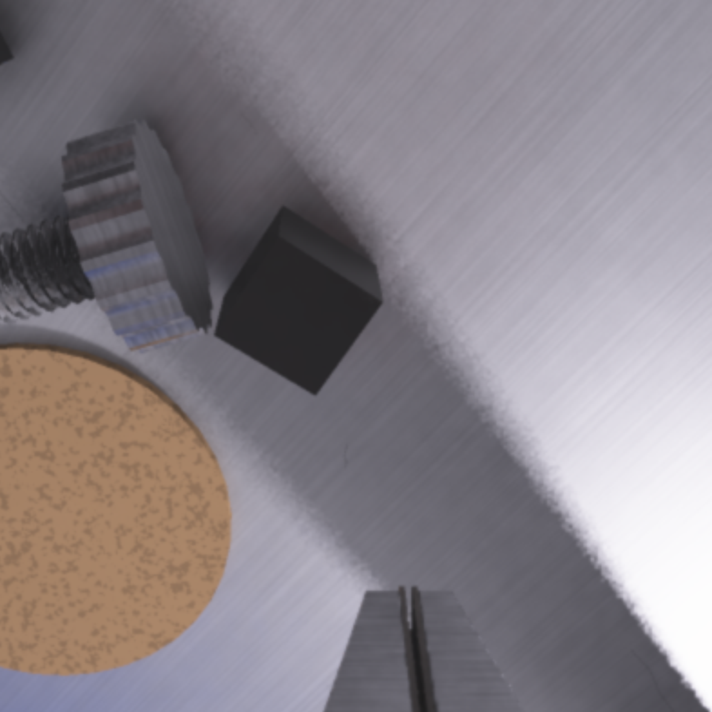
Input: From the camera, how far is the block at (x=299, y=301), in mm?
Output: 226 millimetres.
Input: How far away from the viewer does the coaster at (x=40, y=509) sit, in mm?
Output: 270 millimetres.
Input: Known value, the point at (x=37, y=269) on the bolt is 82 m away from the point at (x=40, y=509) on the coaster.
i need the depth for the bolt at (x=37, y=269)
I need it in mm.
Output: 216 millimetres.
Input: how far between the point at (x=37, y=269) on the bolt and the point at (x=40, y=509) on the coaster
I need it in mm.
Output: It looks closer to 82 millimetres, so I'd double-check that 82 m.
